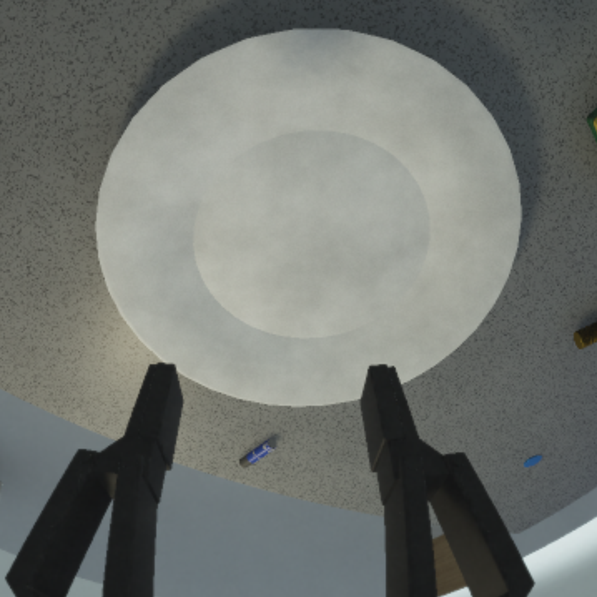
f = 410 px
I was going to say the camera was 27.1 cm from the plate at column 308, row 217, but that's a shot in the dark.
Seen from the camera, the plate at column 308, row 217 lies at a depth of 21.7 cm.
